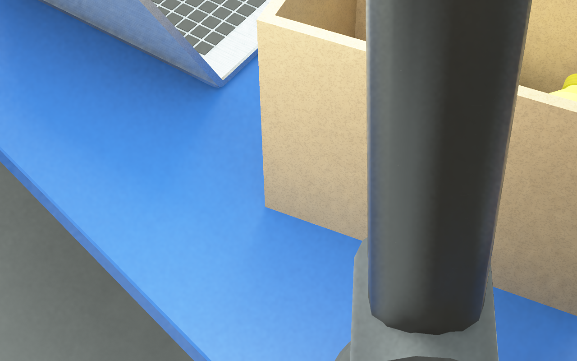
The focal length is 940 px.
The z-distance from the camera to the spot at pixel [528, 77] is 873 mm.
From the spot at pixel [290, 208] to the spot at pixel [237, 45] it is 229 mm.
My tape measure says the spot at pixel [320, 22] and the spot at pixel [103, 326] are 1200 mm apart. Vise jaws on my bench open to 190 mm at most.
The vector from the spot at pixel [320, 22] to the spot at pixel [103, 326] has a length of 1200 mm.
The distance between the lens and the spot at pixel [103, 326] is 1884 mm.
